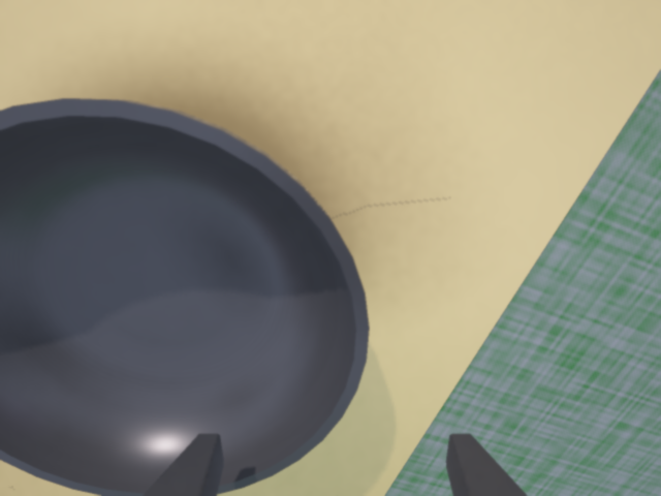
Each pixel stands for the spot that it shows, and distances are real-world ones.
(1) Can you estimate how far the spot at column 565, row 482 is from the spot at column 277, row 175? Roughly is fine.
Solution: ~16 cm.
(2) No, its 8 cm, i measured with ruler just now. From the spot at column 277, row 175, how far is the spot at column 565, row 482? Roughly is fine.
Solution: 8 cm.
